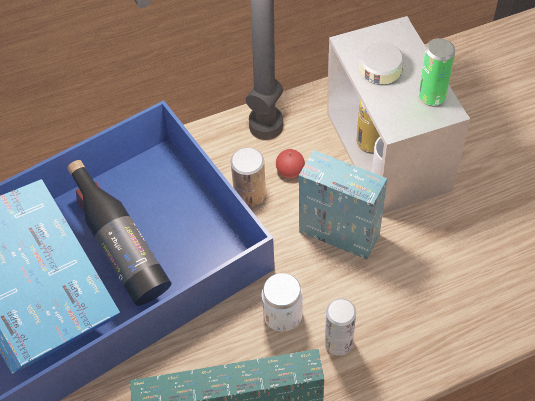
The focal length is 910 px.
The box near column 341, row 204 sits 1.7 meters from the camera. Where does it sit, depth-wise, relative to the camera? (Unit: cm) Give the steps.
Depth ≈ 170.0 cm (from the question)
Answer: 170.0 cm
